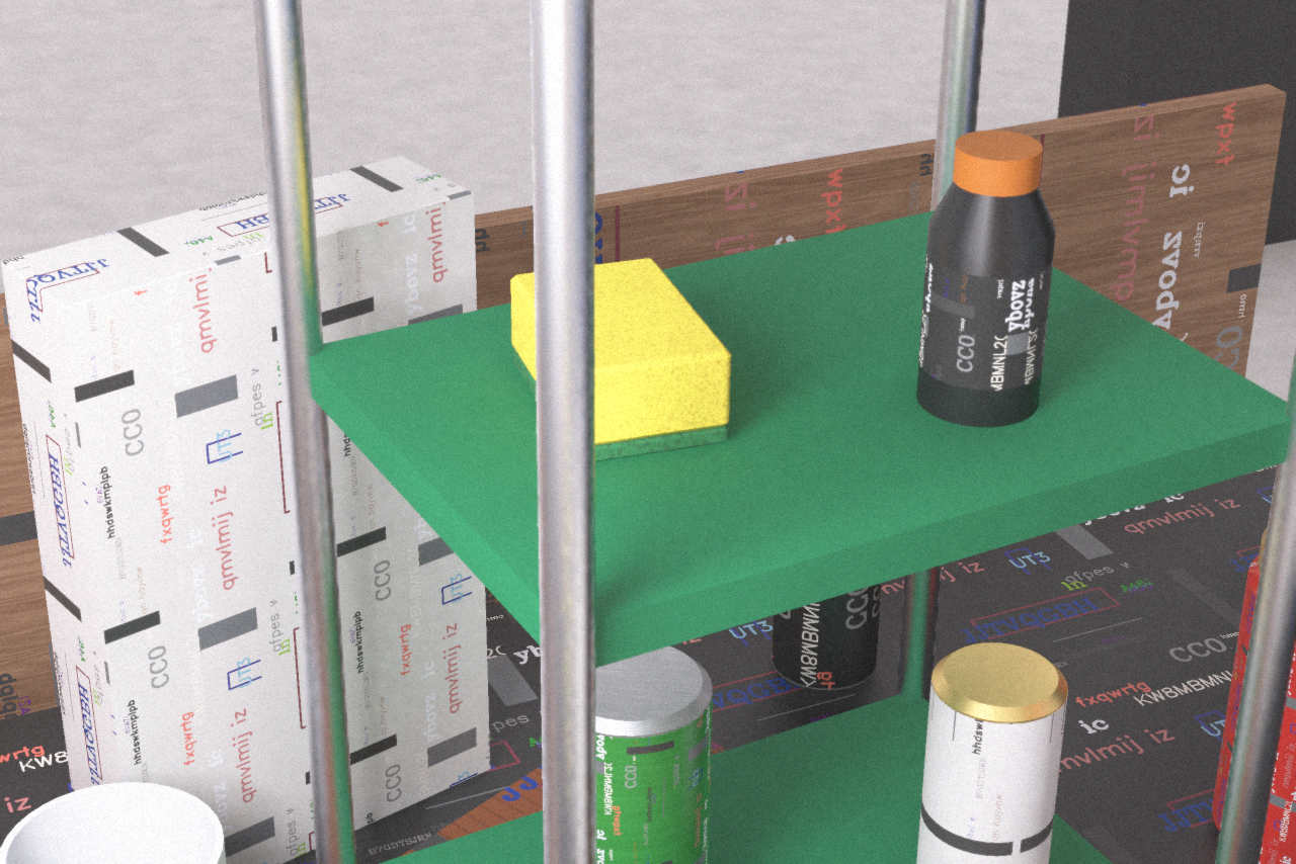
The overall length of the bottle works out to 10.5cm.
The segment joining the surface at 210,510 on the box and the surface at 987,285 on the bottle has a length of 33.4cm.
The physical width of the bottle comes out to 4.4cm.
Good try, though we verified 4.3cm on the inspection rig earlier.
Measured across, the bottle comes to 4.3cm.
